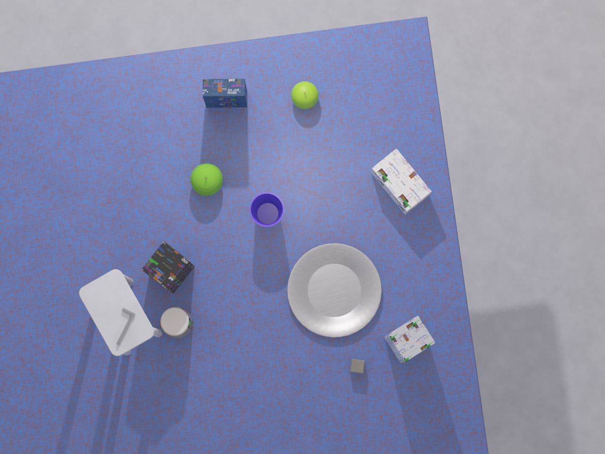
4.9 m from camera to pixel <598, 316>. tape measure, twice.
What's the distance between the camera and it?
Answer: It's 4.9 m away.
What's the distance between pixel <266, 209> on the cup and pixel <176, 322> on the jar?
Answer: Straight line: 0.34 m.
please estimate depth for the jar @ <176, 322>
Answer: 3.88 m from the camera.
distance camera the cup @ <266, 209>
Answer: 4.01 m from the camera.
